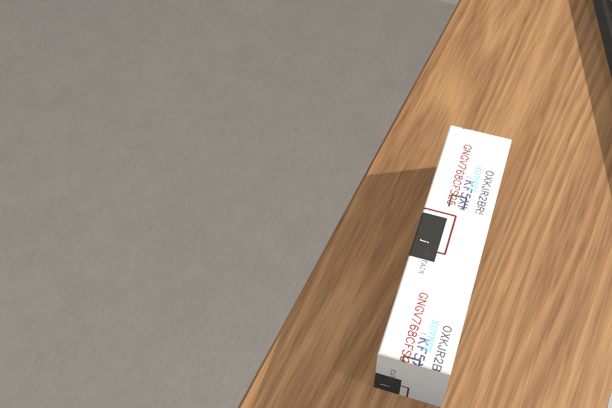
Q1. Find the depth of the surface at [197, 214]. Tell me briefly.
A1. Depth: 1.76 m.

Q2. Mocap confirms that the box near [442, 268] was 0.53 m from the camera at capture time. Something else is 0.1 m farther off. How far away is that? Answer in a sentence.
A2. It works out to 0.63 m.

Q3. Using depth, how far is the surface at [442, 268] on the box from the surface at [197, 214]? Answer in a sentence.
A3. I get 1.24 m.

